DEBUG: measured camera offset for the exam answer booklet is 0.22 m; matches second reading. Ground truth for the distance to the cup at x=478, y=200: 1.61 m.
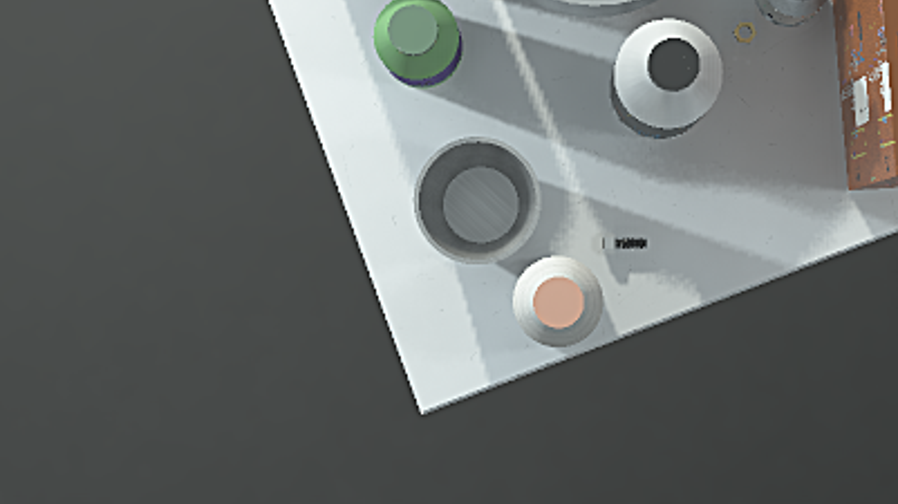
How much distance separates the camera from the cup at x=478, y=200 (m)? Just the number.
1.61
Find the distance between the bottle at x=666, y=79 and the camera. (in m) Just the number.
1.42
